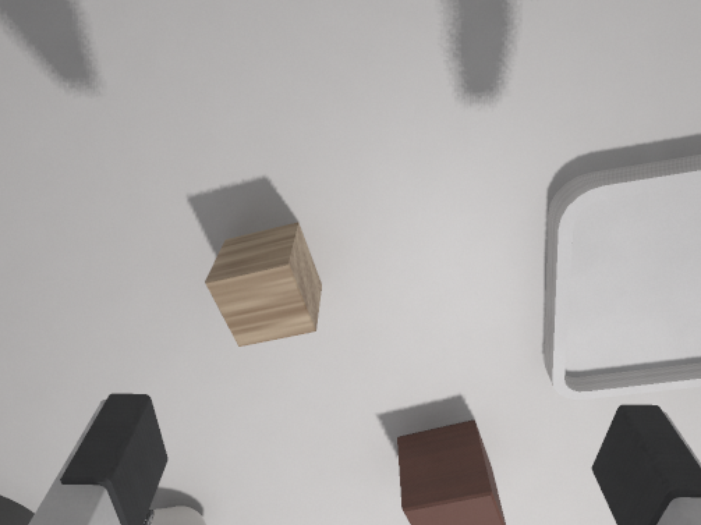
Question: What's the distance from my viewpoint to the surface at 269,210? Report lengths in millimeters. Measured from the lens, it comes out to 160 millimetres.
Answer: 160 millimetres

